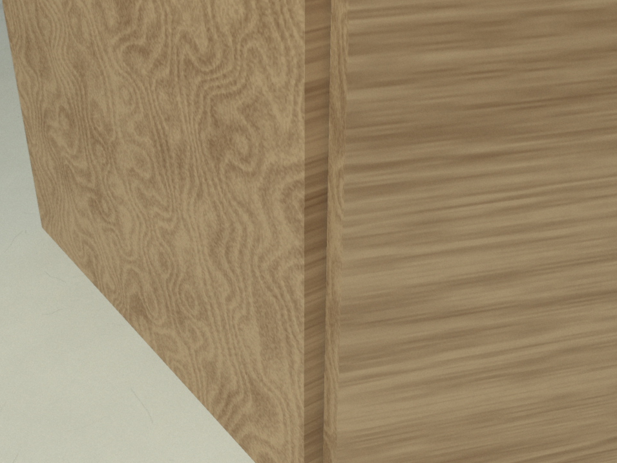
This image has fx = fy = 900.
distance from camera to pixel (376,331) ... 23.8 centimetres
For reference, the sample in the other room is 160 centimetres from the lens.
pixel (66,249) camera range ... 41.5 centimetres
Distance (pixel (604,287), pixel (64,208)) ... 24.3 centimetres
